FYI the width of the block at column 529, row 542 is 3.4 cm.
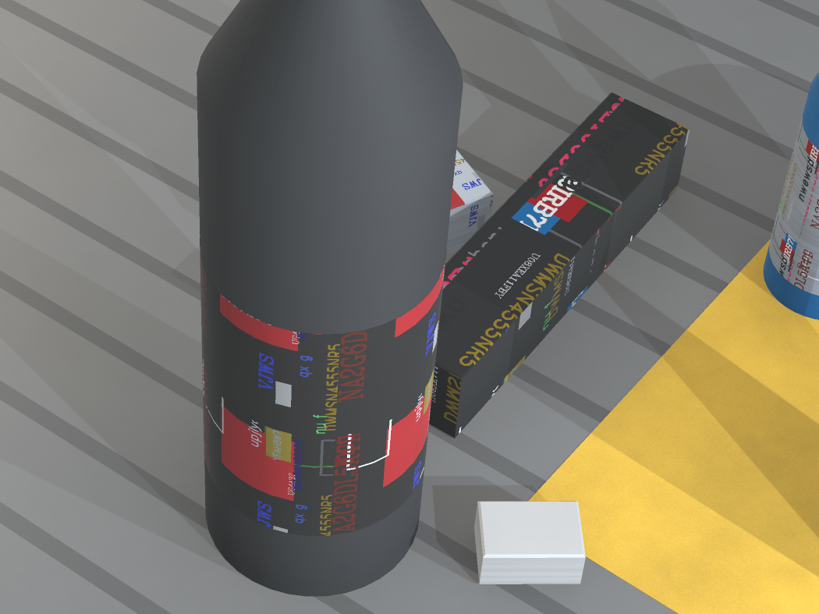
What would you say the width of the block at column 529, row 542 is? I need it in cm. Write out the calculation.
True size = 3.4 cm (as stated)
No estimate is needed, so the answer is 3.4 cm.
